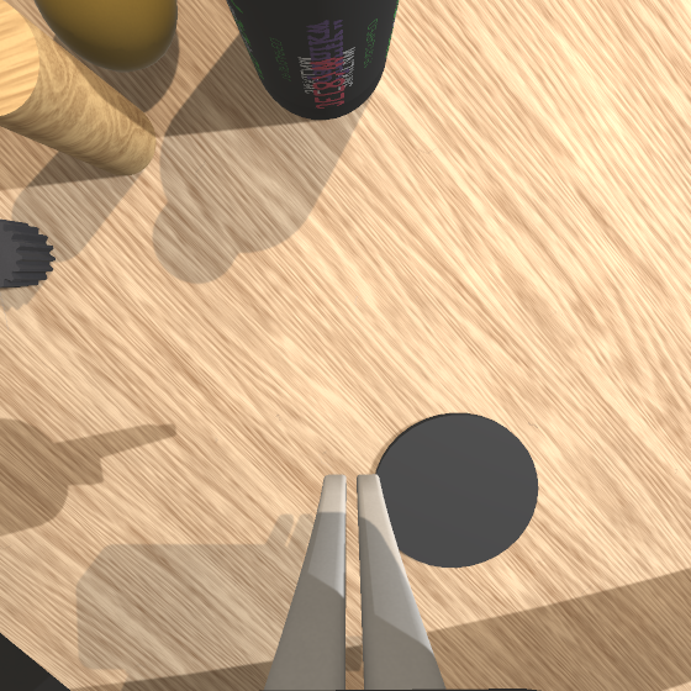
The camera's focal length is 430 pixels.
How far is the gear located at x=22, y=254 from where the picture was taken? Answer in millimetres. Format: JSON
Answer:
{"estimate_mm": 191}
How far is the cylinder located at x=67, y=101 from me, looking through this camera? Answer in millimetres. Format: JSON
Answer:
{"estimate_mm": 139}
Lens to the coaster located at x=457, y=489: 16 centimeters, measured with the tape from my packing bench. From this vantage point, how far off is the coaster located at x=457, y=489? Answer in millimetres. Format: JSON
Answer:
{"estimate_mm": 160}
